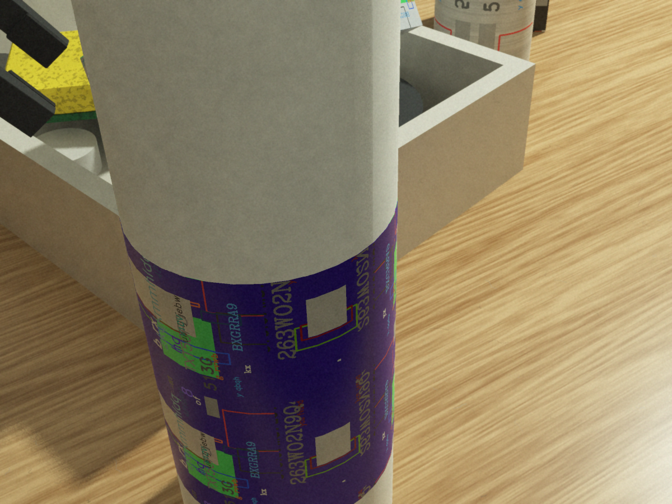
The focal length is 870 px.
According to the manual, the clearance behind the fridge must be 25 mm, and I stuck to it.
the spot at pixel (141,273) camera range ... 262 mm
